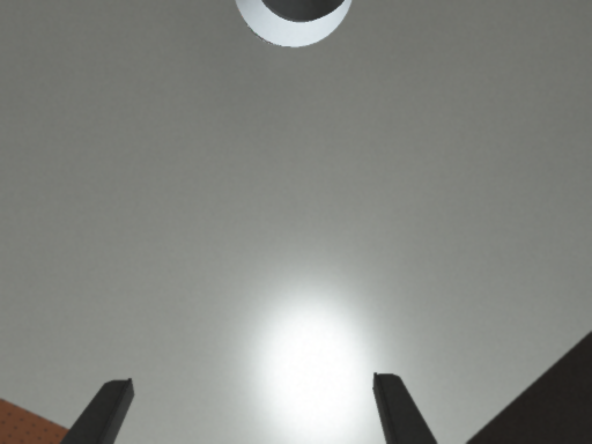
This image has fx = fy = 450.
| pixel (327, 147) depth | 0.277 m |
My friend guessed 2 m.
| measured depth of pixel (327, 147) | 0.277 m |
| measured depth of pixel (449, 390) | 0.357 m |
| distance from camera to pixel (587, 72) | 0.273 m |
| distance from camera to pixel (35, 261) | 0.289 m |
